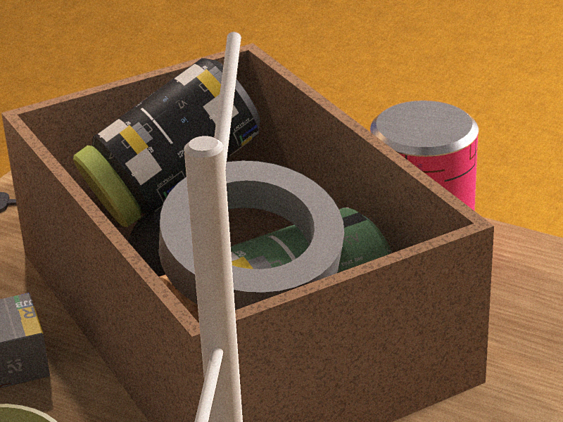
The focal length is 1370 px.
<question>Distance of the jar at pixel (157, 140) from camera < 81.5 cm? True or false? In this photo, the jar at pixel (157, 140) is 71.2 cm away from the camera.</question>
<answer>true</answer>
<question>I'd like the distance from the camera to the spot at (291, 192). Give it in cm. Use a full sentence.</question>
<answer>The camera is separated from the spot at (291, 192) by 67.5 cm.</answer>
